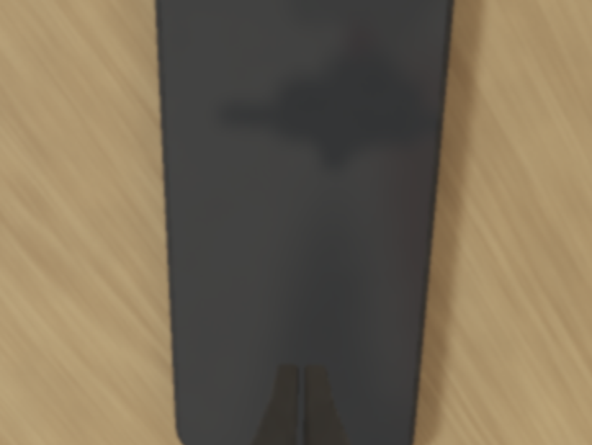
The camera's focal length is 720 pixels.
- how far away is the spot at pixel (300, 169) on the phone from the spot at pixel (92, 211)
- 2.5 inches
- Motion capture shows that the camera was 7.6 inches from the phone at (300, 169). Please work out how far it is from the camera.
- 7.6 inches
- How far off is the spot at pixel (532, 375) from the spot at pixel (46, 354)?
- 5.9 inches
